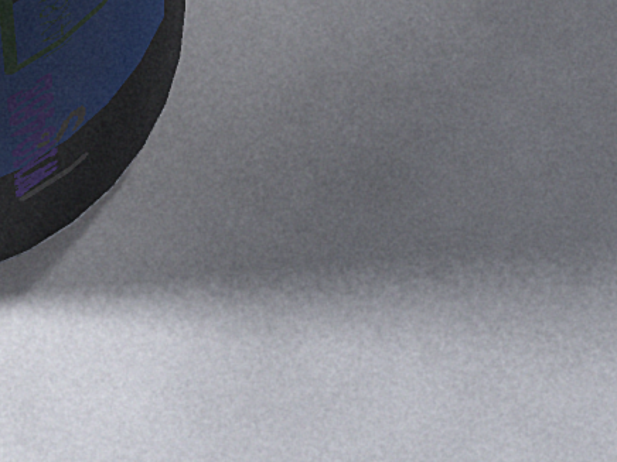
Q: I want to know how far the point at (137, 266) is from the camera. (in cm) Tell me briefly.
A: The camera is separated from the point at (137, 266) by 67.1 cm.
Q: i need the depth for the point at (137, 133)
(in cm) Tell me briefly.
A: The point at (137, 133) sits 66.7 cm from the camera.
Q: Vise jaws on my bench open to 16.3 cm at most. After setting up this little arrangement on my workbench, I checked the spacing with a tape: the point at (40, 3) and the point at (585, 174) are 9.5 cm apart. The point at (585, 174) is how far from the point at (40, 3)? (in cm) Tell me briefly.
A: Between the point at (40, 3) and the point at (585, 174), the distance is 9.5 cm.
